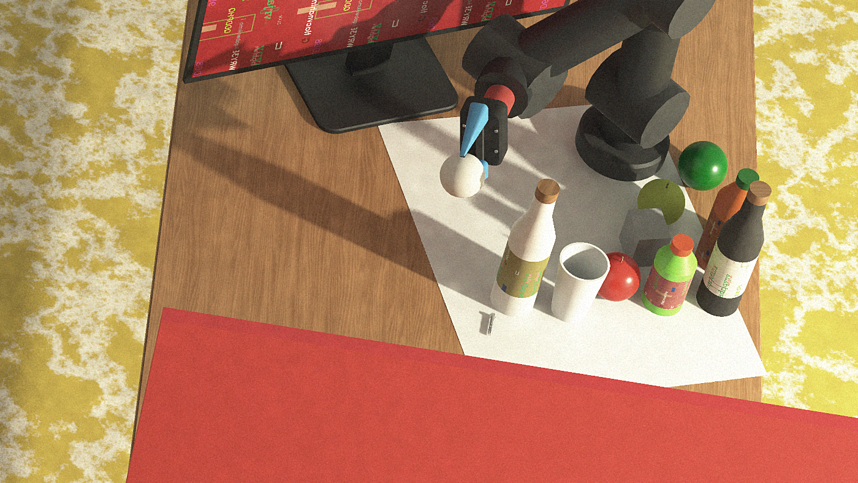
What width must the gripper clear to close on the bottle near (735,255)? Approximately 0.06 m.
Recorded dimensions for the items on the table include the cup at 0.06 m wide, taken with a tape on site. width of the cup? 0.06 m
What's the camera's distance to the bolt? That's 4.83 m.
